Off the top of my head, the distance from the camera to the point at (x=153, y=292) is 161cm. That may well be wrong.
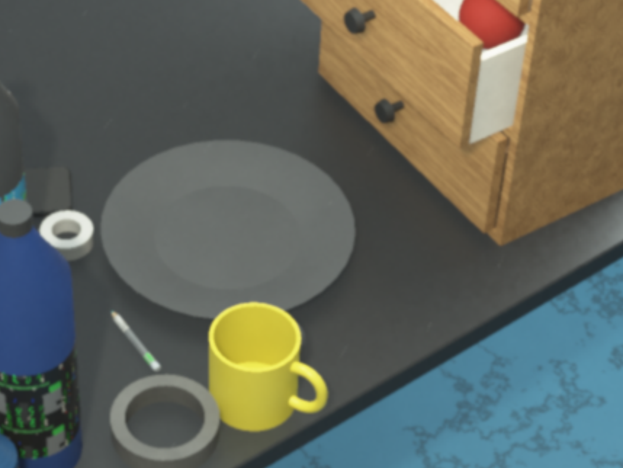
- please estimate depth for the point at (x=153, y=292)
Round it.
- Maybe 181cm.
